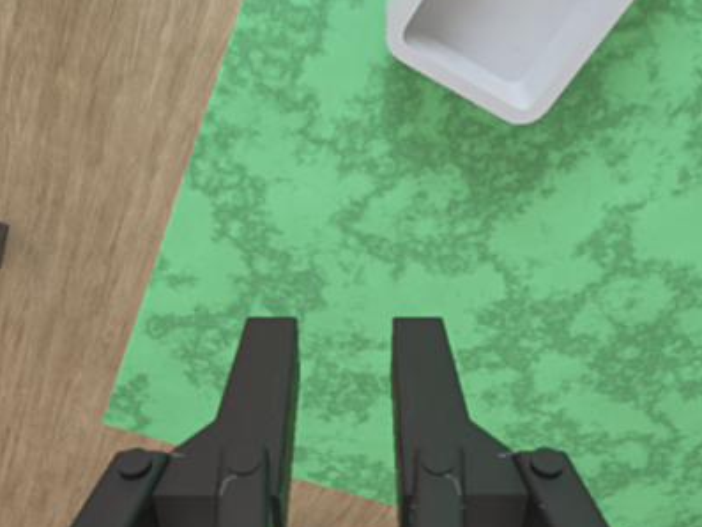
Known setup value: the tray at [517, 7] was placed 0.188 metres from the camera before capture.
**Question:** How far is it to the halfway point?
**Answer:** 0.094 metres

